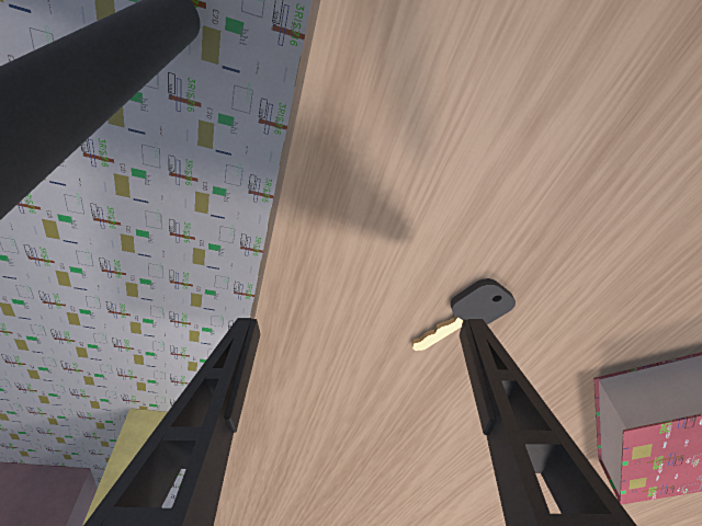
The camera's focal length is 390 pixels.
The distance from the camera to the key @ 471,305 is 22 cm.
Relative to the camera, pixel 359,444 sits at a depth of 34 cm.
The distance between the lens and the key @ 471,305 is 22 cm.
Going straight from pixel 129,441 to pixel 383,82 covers 259 cm.
